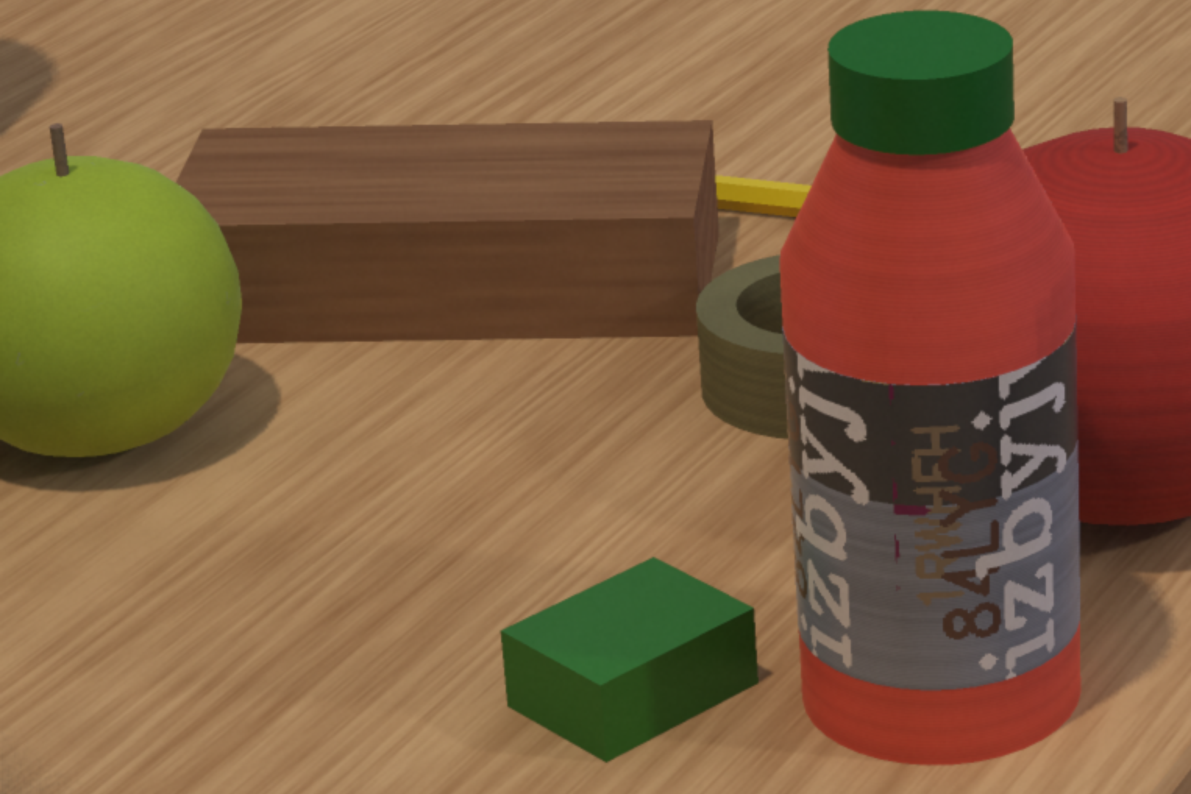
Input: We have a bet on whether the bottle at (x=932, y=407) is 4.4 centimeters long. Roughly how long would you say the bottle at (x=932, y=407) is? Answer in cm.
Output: 12.8 centimeters.
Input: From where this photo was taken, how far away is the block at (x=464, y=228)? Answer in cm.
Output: 78.4 centimeters.
